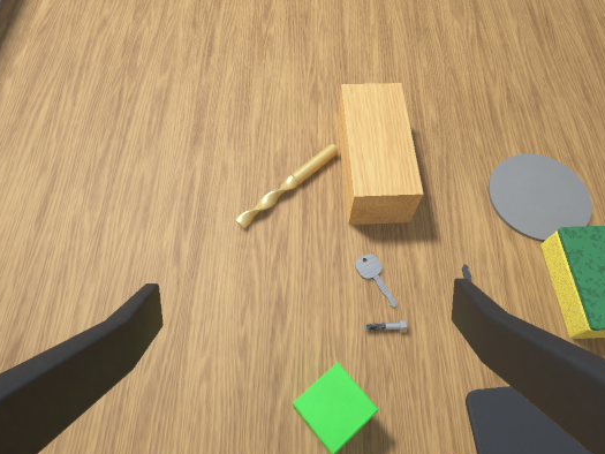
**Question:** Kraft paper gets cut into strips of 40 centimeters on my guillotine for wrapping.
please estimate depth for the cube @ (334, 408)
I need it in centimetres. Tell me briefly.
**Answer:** The distance between the lens and the cube @ (334, 408) is 28.6 centimeters.

